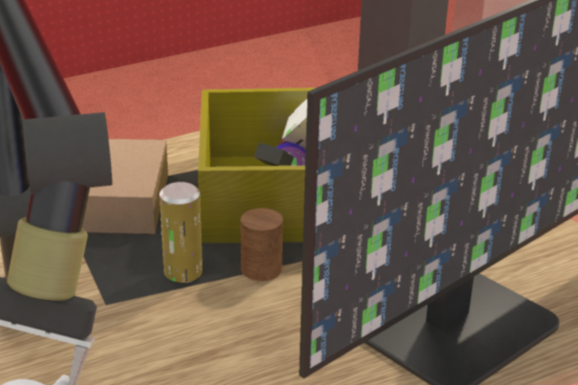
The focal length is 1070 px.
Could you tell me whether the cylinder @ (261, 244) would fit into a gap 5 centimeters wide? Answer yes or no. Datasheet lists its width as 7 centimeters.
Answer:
No.
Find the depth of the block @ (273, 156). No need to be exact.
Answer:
198 centimeters.
